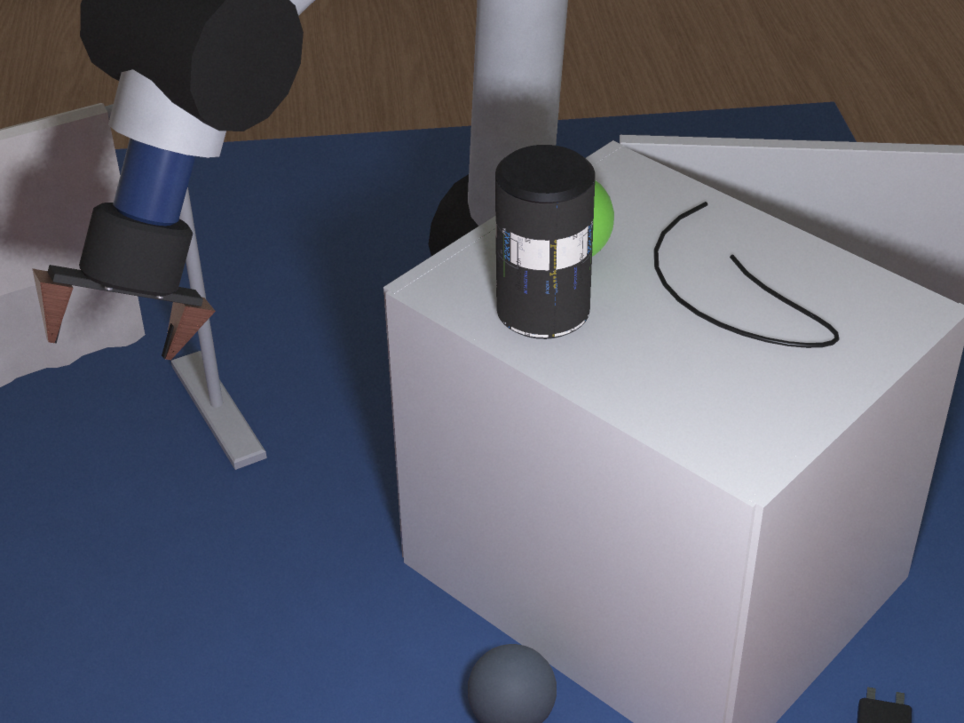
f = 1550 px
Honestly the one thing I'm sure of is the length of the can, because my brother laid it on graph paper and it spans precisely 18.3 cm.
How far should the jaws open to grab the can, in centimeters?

roughly 8.8 cm

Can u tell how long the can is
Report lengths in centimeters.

18.3 cm

